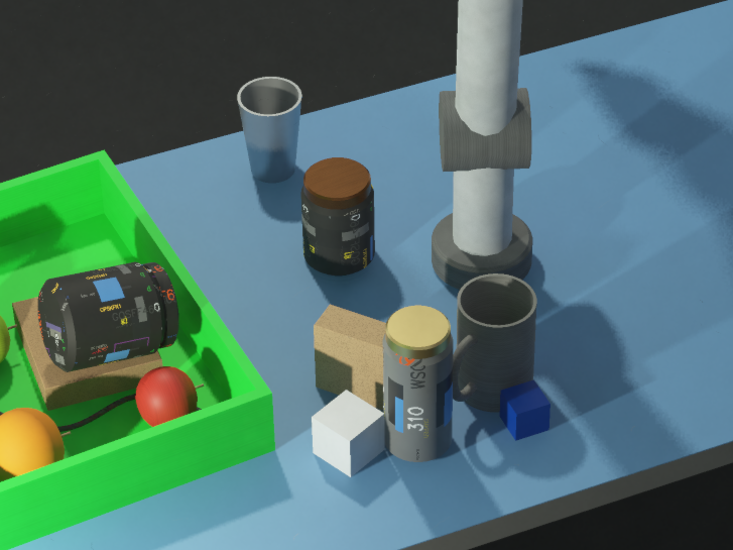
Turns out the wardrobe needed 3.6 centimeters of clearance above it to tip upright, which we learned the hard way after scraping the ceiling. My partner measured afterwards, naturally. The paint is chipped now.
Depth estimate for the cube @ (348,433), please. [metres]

roughly 2.27 metres

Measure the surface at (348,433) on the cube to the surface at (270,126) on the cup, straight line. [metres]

roughly 0.42 metres

